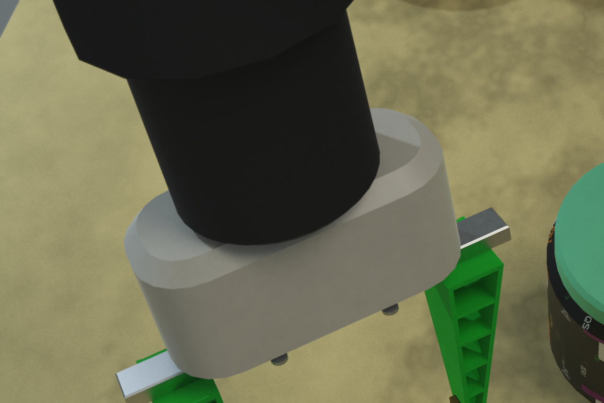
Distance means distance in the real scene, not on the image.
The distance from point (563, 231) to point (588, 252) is 0.013 m.
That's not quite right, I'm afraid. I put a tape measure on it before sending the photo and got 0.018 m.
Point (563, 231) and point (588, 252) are 0.018 m apart.
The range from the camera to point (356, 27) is 0.918 m.
